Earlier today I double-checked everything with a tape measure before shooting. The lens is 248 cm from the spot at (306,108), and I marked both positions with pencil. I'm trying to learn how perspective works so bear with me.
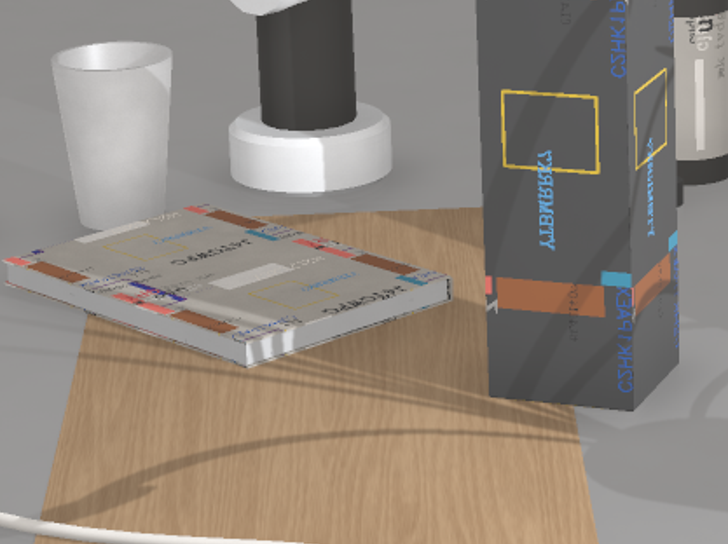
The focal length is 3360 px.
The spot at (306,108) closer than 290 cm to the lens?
Yep
